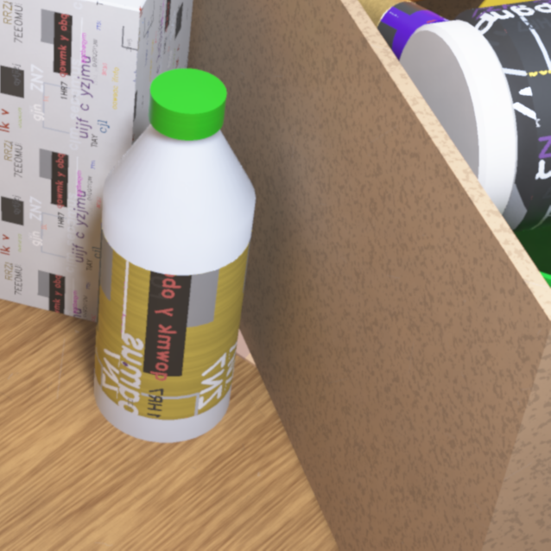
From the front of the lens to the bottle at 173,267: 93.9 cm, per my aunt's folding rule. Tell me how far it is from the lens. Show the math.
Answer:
Distance = 93.9 cm (your figure)
No estimate is needed, so the answer is 93.9 cm.
